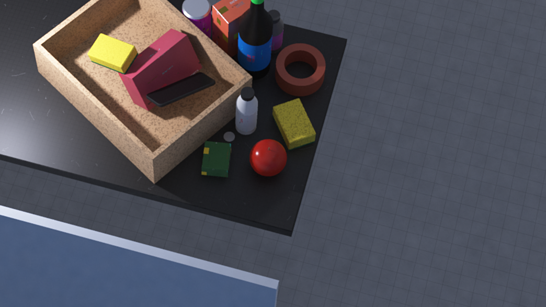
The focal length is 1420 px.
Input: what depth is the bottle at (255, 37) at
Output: I'd estimate 10.3ft.
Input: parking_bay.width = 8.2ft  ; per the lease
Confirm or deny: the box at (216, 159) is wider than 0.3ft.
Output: no
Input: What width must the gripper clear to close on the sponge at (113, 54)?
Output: Something like 0.2ft.
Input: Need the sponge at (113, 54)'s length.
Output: Around 0.3ft, longest side.
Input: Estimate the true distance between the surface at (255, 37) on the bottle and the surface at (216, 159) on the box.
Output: I'd say 0.9ft.
